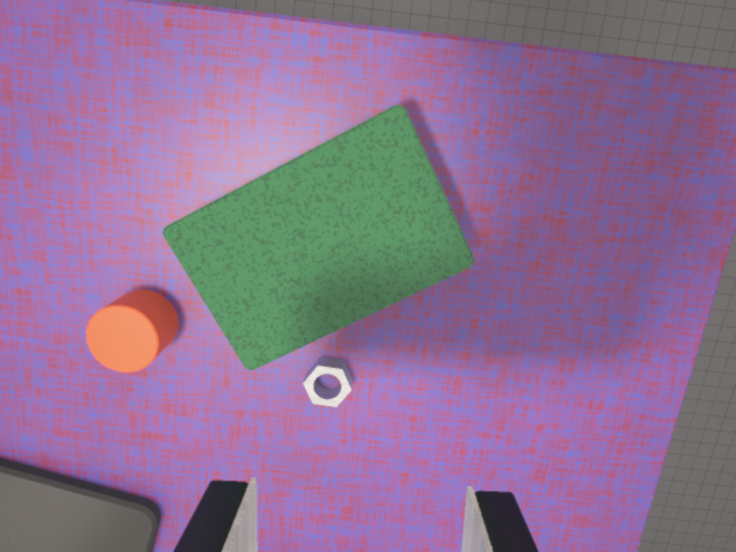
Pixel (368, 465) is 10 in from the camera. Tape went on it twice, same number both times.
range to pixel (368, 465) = 10 in
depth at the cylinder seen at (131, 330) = 8 in
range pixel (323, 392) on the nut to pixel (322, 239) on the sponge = 3 in
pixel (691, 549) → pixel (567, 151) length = 60 in
